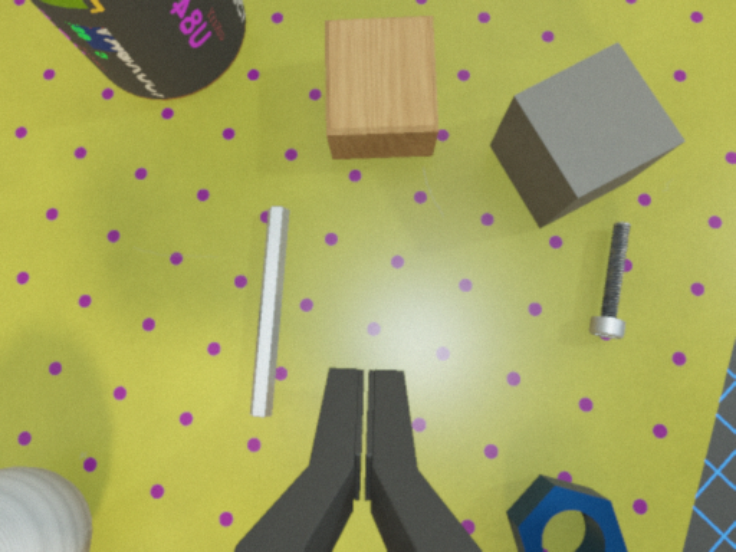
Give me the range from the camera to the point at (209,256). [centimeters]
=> 16 centimetres
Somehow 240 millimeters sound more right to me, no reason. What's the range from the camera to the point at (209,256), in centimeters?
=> 16 centimetres
